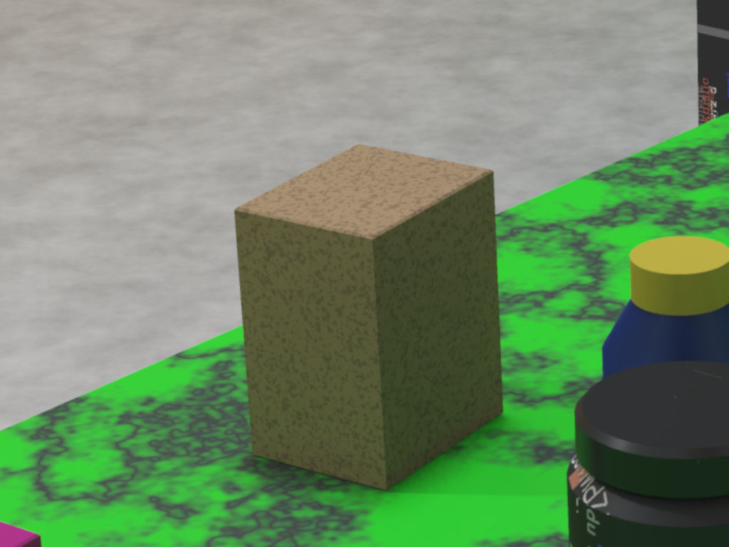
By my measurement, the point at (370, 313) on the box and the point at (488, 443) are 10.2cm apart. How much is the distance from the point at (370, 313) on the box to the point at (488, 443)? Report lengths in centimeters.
10.2cm

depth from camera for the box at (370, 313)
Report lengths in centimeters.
128.5cm

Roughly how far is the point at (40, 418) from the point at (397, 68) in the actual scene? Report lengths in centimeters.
308cm

